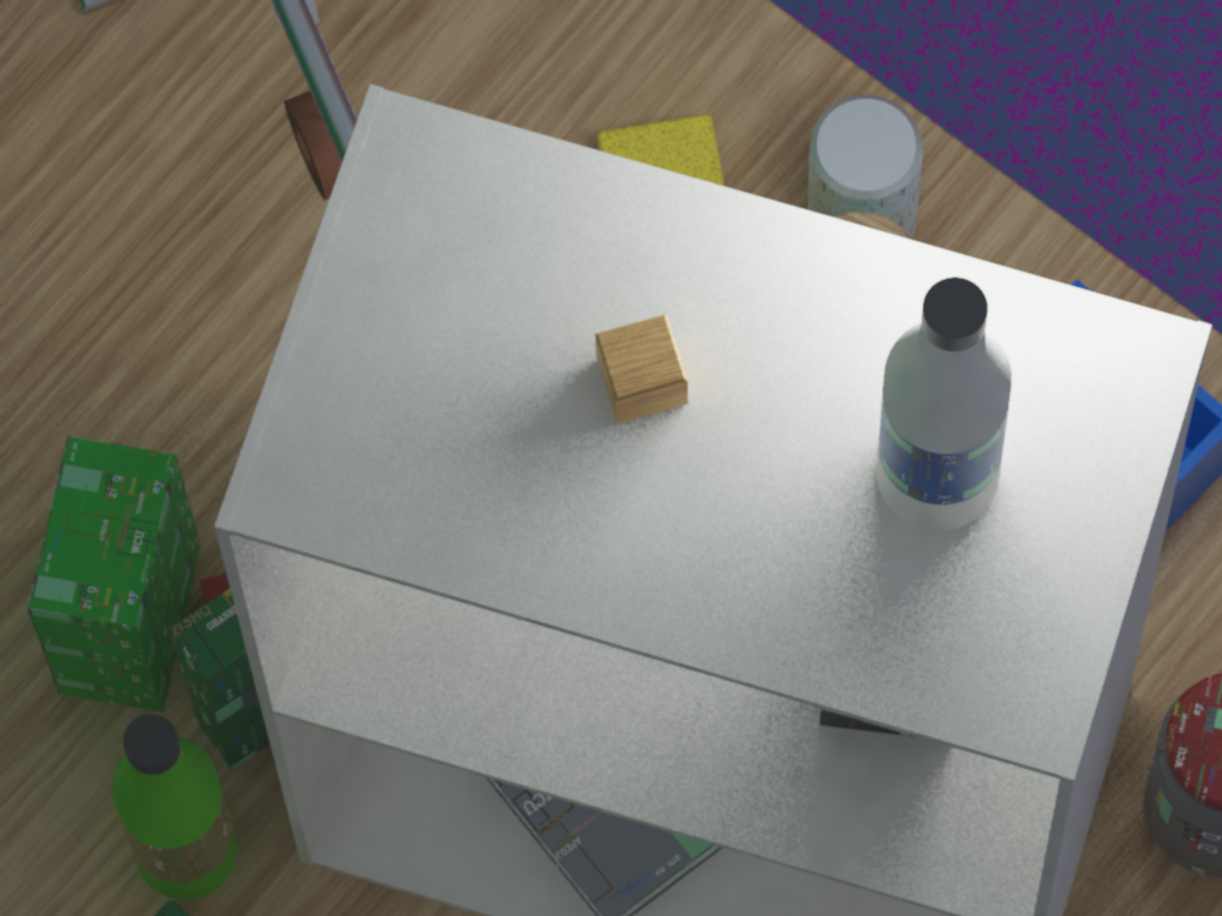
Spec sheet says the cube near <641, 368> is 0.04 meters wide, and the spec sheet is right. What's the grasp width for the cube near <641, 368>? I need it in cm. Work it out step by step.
True size ≈ 4.0 cm (from the question)
So the width is 4.0 cm.
